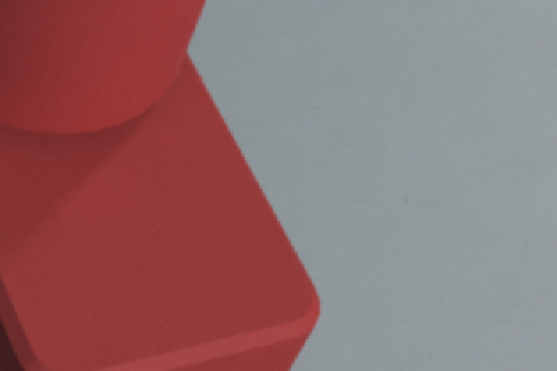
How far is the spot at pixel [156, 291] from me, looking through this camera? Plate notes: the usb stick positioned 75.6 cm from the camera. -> roughly 27 cm
